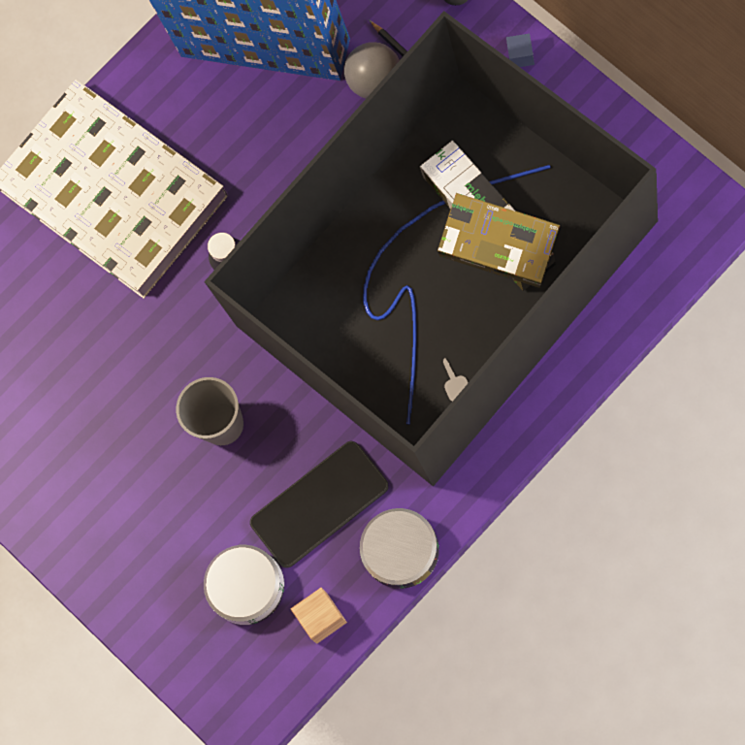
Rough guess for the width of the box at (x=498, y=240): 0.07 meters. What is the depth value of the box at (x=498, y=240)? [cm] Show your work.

Actual size: about 7.1 cm
Endpoints: (488, 270), (507, 208)
Size in the image = sqrt((507 - 488)^2 + (270 - 208)^2) = 65 px
Focal length: about 2080 px
Distance from the camera = focal length * actual size / size in the image = 2080 * 7.1 / 65 = 227.2 cm
